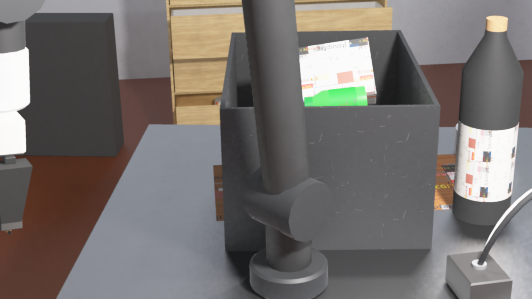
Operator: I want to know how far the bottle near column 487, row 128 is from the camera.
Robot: 4.2ft.
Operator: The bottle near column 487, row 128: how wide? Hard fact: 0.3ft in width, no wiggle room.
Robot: 0.3ft.
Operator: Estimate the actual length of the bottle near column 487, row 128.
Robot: 1.1ft.
